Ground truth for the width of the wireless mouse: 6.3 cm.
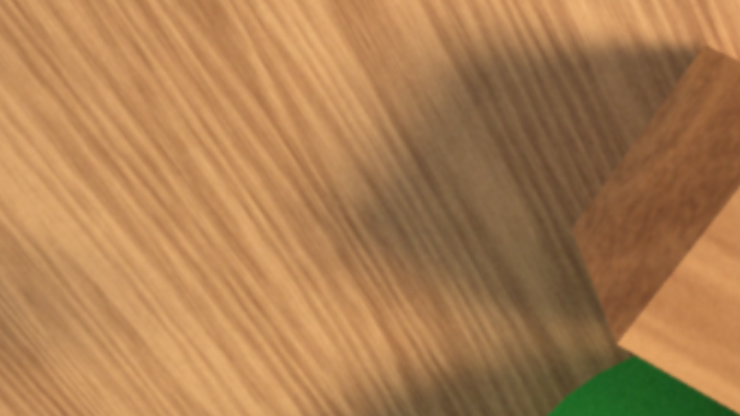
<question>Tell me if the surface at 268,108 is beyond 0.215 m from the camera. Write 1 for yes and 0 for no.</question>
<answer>0</answer>
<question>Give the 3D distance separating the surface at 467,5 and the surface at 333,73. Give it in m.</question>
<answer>0.032 m</answer>
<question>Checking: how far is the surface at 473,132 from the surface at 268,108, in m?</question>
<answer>0.044 m</answer>
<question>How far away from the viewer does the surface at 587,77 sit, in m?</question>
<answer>0.156 m</answer>
